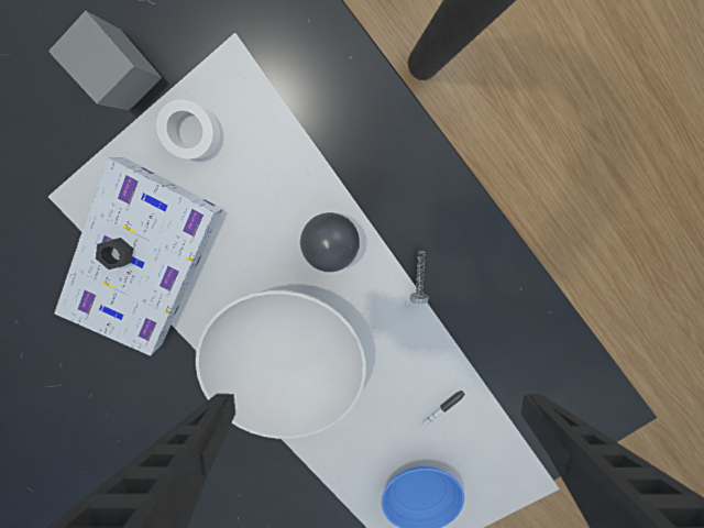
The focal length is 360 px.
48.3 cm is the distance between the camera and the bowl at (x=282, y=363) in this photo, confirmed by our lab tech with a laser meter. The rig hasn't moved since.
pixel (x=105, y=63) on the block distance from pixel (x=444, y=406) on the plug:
55.5 cm
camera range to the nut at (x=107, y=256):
40.2 cm
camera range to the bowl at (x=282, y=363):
48.3 cm
